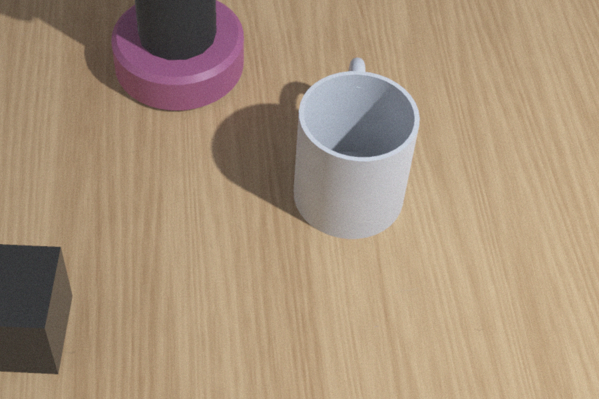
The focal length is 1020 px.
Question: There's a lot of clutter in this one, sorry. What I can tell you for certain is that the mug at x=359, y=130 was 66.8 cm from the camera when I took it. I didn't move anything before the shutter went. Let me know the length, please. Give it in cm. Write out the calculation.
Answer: Depth ≈ 66.8 cm (as stated)
Endpoints: (334, 236), (368, 72)
Size in the image = √((368 - 334)² + (236 - 72)²) = 167 px
True size = depth × size in the image / focal length = 66.8 × 167 / 1020 = 10.9 cm
